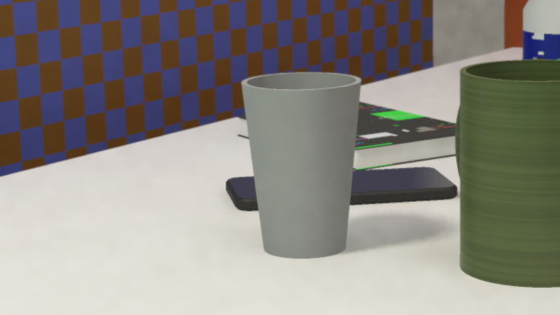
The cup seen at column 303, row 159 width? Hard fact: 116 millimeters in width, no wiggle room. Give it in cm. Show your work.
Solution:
Physical size = 11.6 cm (given)
There's nothing to calculate: the width is 11.6 cm.
